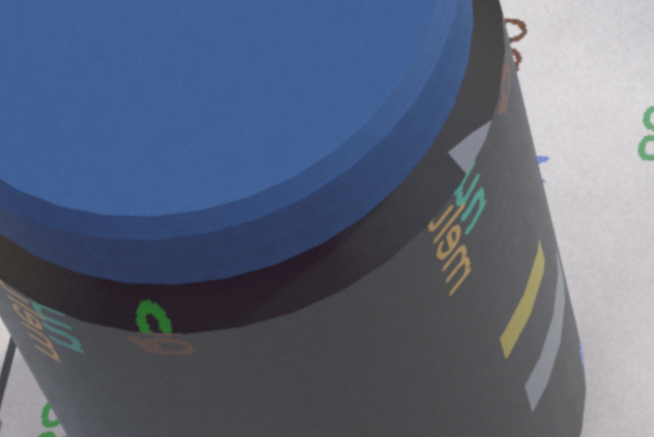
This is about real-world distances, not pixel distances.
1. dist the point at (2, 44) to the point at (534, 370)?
approx 9.6cm
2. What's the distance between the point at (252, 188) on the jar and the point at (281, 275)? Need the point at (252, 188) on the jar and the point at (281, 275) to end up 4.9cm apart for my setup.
Approximately 1.7cm.
